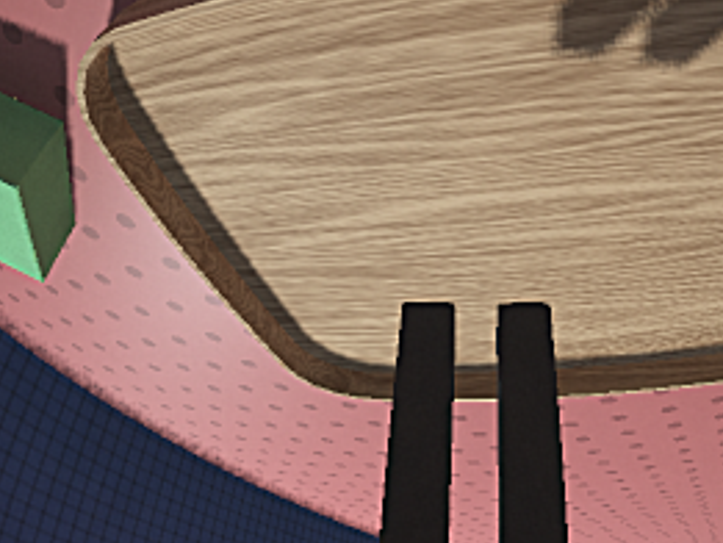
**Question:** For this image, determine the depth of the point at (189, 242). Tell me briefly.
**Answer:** Somewhere near 21 cm.

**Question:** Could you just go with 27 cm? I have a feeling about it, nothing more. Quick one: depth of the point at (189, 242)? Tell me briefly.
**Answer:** Depth: 21 cm.

